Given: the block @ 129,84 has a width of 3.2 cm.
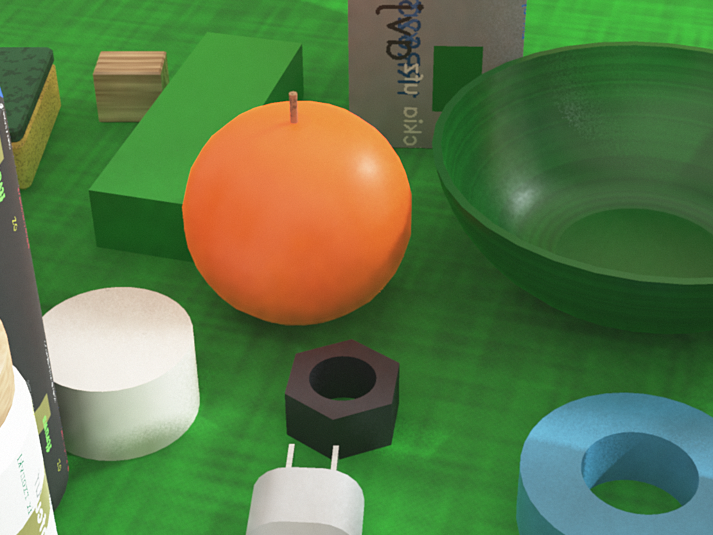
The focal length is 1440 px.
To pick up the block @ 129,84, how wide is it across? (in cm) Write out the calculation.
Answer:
Actual span = 3.2 cm (as stated)
Answer: 3.2 cm
